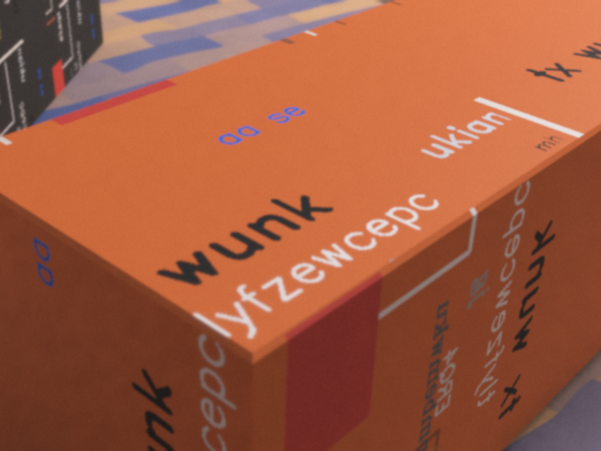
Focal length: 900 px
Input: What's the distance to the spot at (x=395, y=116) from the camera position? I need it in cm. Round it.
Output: 17 cm
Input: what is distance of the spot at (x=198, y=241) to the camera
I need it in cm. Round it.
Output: 13 cm
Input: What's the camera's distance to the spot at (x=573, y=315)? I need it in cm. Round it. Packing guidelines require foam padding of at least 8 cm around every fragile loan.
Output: 20 cm
